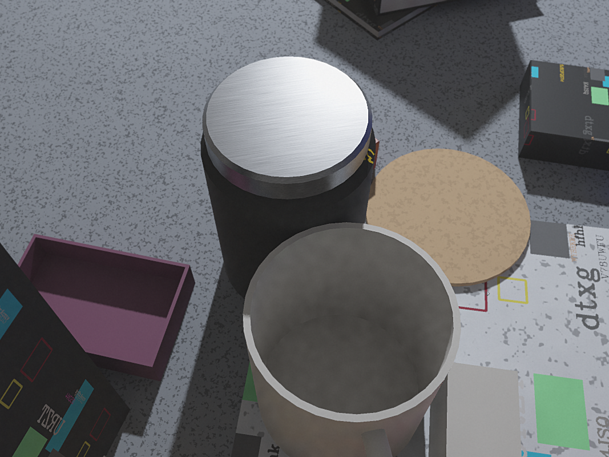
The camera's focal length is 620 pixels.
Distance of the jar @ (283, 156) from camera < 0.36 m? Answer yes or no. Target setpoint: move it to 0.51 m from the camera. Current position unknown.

Yes.

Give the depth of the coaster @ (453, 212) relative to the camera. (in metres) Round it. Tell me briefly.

Seen from the camera, the coaster @ (453, 212) lies at a depth of 0.4 m.

